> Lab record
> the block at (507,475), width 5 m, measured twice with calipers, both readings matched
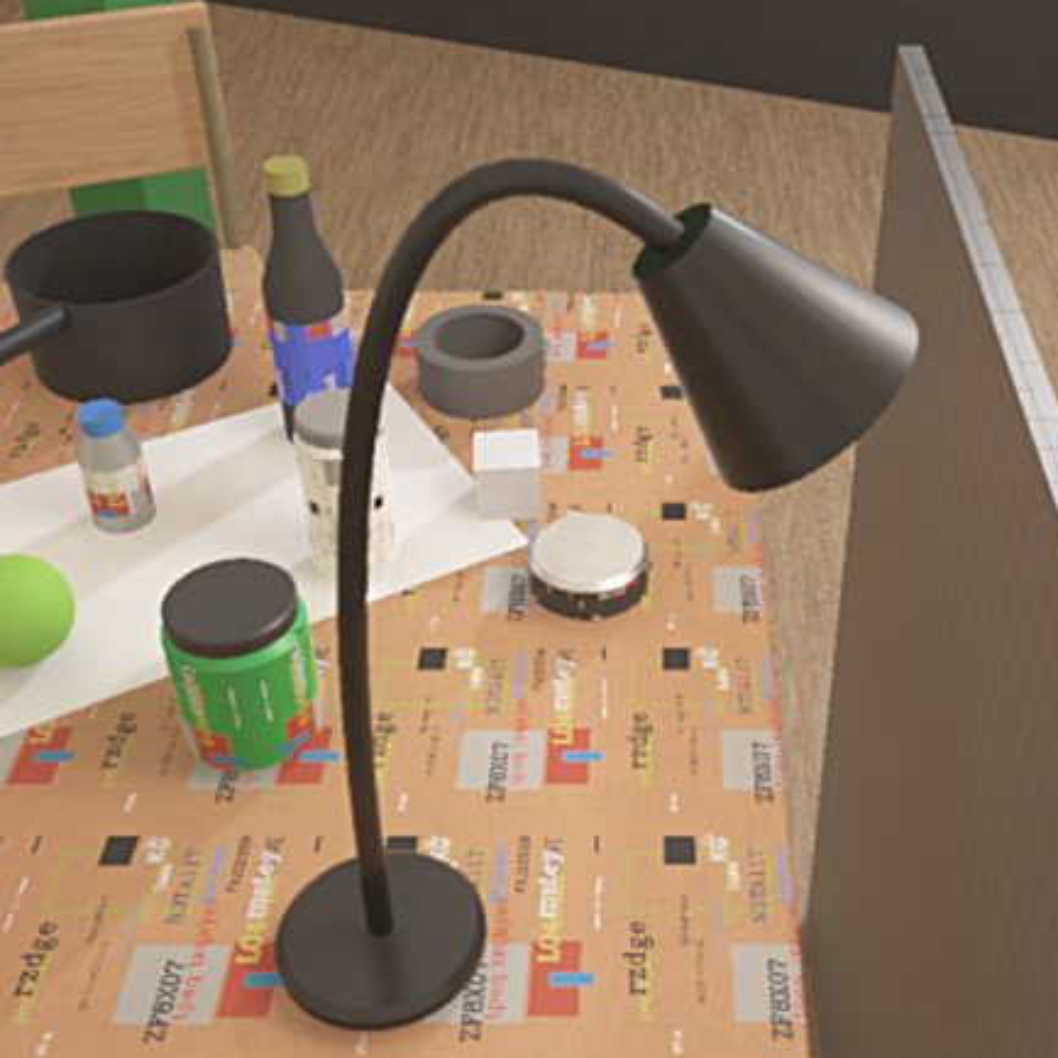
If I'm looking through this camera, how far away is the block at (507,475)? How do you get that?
5 m can't be right, so I'll go by the picture.
True span ~ 4.6 cm
Opposite edges: (475, 477), (538, 473)
Span in pixels = sqrt((538 - 475)**2 + (477 - 473)**2) = 63 px
Focal length ~ 1540 px
Depth = focal length * true span / span in pixels = 1540 * 4.6 / 63 = 112.4 cm
